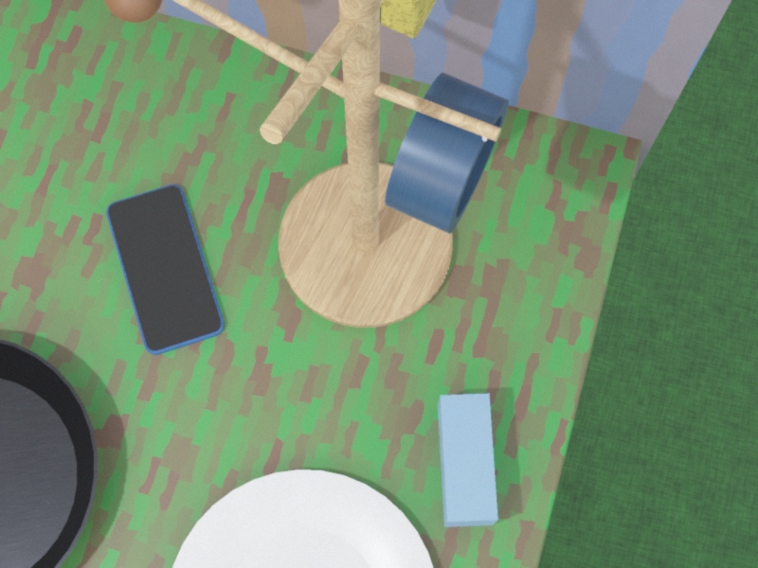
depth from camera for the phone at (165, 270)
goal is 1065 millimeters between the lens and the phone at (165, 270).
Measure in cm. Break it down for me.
Real size ≈ 15.0 cm
Edges: (140, 194), (187, 344)
Size in the image = √((187 - 140)² + (344 - 194)²) = 157 px
Focal length ≈ 1180 px
Depth = focal length · real size / size in the image = 1180 · 15.0 / 157 = 112.7 cm
